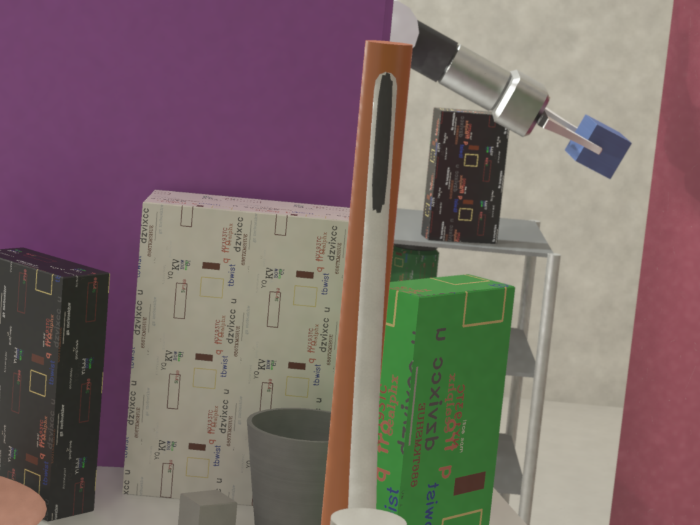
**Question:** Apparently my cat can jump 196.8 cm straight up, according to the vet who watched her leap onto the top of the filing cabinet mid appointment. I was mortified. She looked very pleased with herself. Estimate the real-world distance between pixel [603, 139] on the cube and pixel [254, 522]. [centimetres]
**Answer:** 75.3 cm

